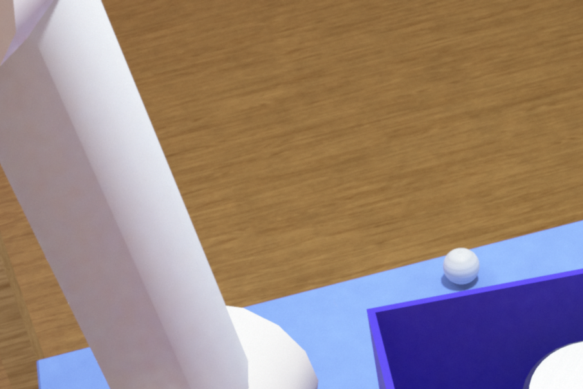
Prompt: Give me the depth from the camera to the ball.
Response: Depth: 977 mm.

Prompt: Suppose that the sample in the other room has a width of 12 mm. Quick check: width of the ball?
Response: Around 26 mm, I'd say.

